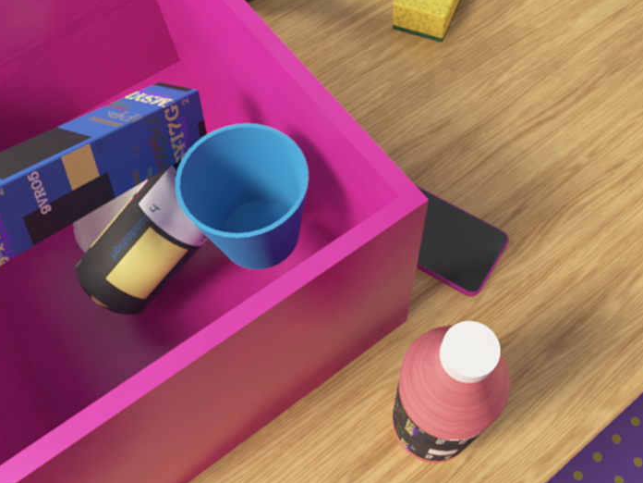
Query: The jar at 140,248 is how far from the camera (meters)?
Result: I'd estimate 0.488 m.
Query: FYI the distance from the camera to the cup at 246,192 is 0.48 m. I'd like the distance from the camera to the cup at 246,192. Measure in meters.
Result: I'll go with the given 0.48 m.
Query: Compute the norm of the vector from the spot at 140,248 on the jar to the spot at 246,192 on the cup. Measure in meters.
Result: It comes to 0.09 m.
